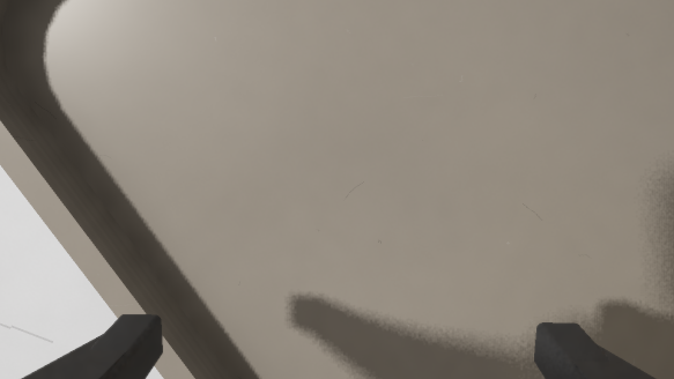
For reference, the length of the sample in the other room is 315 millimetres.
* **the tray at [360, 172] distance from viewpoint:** 162 millimetres
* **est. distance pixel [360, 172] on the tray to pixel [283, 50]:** 40 millimetres
